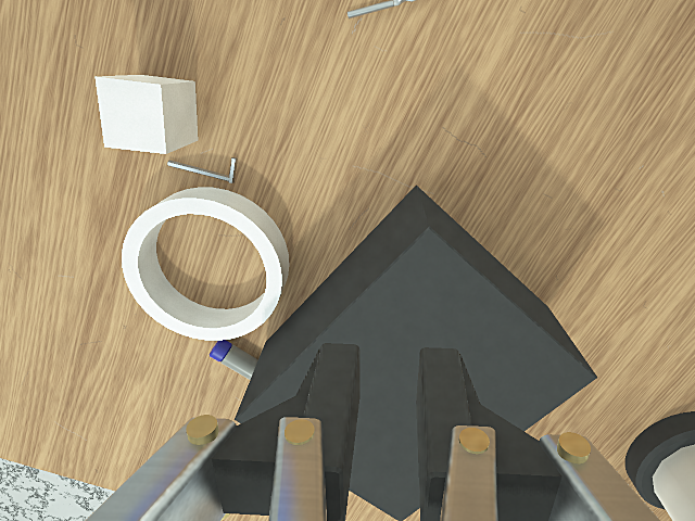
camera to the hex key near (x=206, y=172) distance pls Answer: ~27 centimetres
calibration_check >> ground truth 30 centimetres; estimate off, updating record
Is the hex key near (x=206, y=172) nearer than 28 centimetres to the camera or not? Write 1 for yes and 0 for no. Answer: 0
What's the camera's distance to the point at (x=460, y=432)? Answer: ~7 centimetres
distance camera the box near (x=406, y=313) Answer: ~24 centimetres
